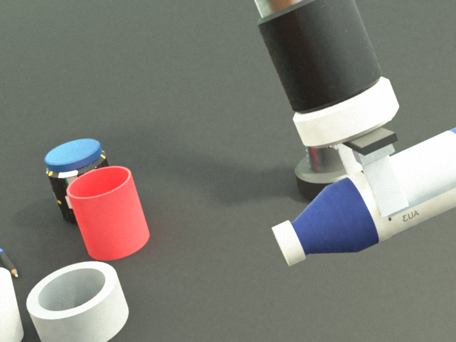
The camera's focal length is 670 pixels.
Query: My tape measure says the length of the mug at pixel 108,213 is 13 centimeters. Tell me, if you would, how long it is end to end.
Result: 13 centimeters
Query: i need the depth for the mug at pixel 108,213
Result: Approximately 86.8 centimeters
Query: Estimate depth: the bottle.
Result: Approximately 47.3 centimeters
